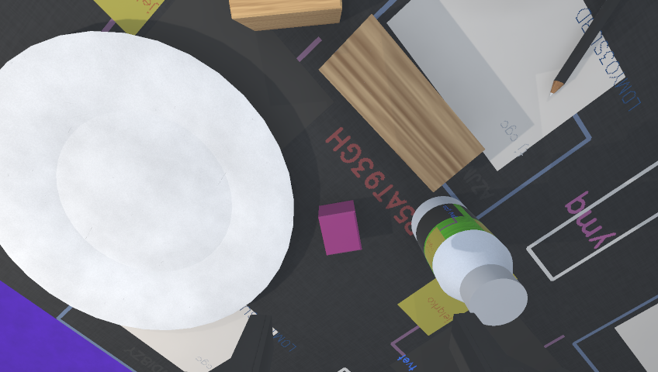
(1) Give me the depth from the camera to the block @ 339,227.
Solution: The depth is 23.5 centimeters.
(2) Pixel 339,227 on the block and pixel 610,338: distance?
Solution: approx 28.1 centimeters
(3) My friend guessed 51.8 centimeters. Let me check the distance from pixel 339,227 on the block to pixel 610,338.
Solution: About 28.1 centimeters apart.
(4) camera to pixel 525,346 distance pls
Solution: Roughly 30.1 centimeters from the viewpoint.
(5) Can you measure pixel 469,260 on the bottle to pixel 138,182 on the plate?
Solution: Straight line: 23.4 centimeters.
